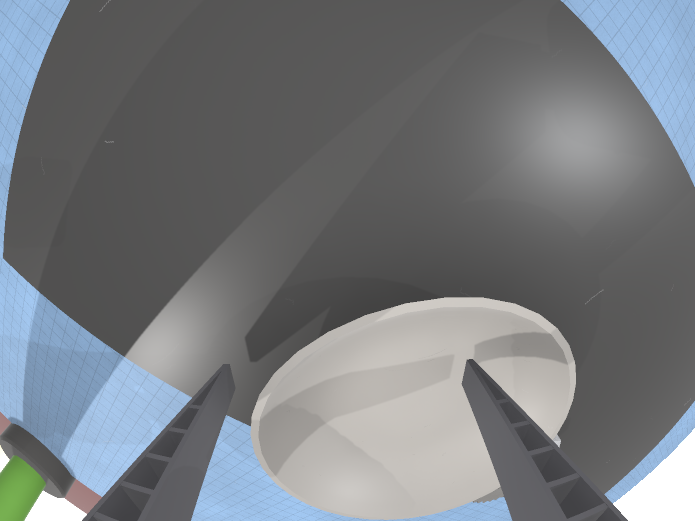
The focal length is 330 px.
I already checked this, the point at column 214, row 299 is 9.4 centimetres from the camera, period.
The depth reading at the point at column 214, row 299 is 9.4 centimetres.
